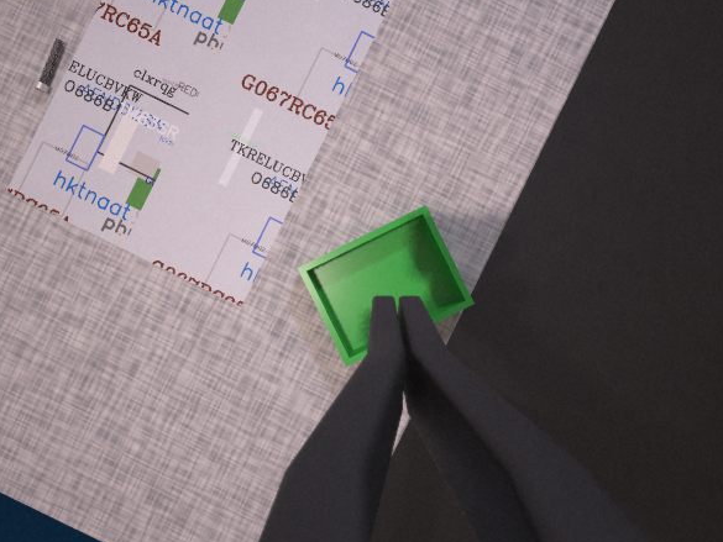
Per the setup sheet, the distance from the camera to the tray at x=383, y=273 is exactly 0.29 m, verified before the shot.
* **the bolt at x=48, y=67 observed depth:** 0.28 m
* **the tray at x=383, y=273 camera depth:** 0.29 m
